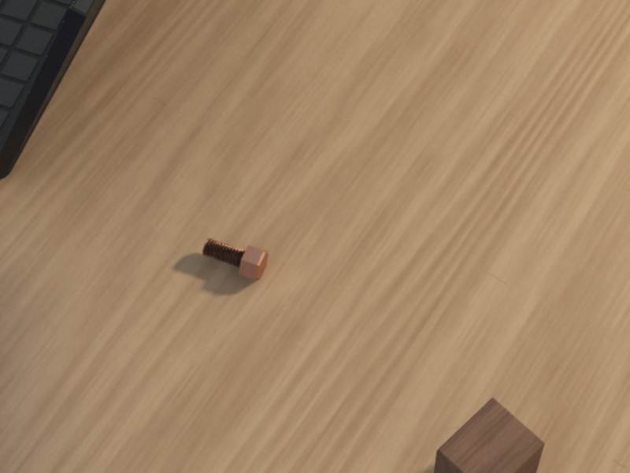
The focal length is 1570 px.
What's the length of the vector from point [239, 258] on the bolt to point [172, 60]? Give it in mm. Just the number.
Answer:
143
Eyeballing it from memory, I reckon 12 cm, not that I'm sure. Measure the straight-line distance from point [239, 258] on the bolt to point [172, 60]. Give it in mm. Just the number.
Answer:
143
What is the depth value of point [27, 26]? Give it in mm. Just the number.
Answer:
892
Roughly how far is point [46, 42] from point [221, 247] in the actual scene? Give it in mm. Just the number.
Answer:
167
